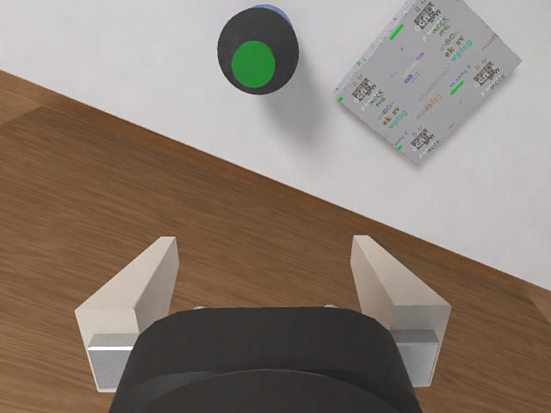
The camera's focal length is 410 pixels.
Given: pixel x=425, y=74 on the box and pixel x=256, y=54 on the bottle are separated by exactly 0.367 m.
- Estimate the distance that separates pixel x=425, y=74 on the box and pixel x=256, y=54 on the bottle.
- I get 0.367 m.
